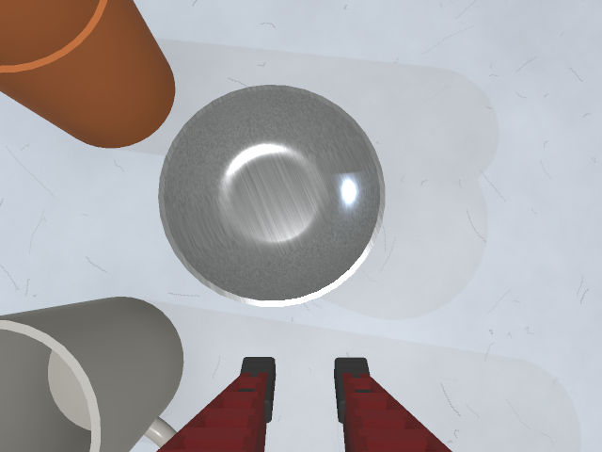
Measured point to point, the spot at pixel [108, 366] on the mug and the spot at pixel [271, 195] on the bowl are 0.13 m apart.
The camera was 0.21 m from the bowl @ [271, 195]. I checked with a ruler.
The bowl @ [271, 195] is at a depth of 0.21 m.
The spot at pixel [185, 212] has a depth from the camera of 0.19 m.
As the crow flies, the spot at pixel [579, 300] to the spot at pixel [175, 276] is 0.25 m.
